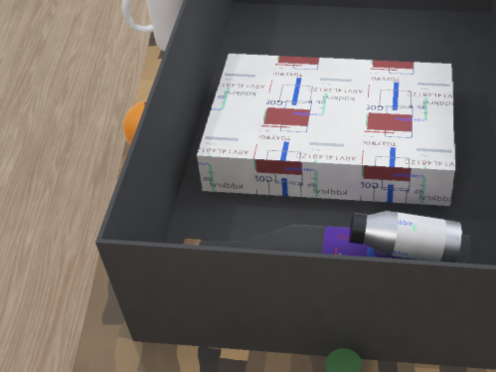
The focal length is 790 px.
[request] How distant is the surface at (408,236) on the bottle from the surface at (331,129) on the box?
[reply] 22.1 cm
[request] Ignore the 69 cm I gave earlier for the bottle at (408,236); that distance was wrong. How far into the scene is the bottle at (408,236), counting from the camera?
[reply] 75.5 cm
